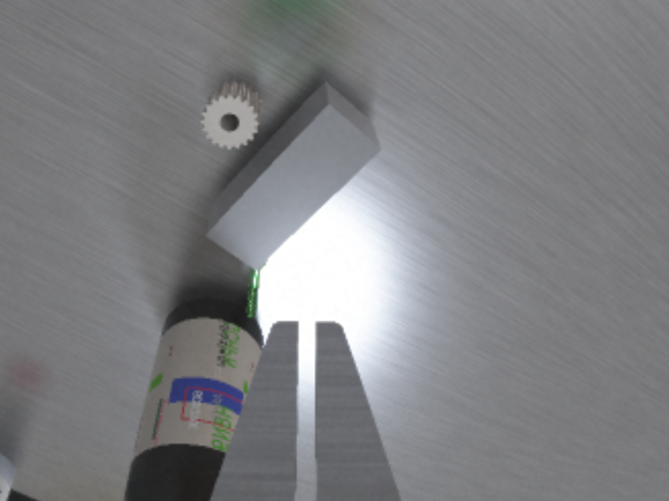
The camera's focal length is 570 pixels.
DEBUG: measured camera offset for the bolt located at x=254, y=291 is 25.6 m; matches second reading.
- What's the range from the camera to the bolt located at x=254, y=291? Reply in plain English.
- I think there's been a mix-up: it looks like 25.6 centimeters, not 25.6 m.
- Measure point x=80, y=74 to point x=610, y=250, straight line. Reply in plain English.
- Close to 25.6 centimeters.
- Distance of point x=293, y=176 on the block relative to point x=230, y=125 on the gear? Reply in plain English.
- That's roughly 3.2 centimeters.
